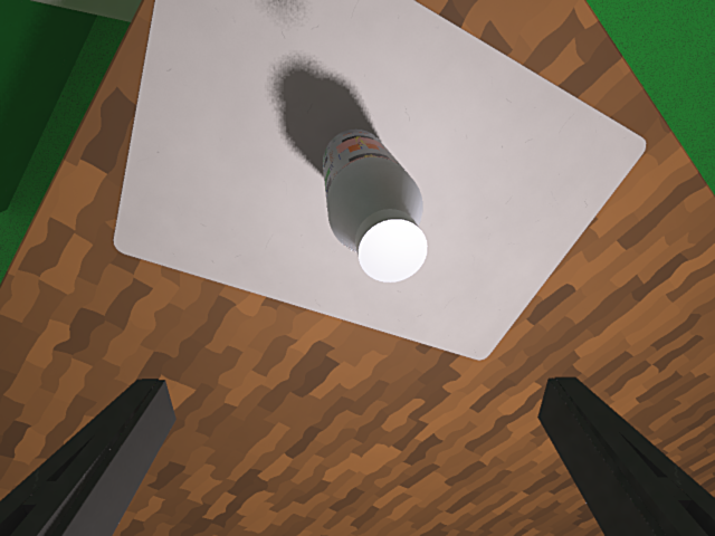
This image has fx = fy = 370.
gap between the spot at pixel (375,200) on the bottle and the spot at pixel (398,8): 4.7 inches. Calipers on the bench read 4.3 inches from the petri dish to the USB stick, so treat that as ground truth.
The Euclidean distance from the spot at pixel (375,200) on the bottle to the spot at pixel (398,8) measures 4.7 inches.
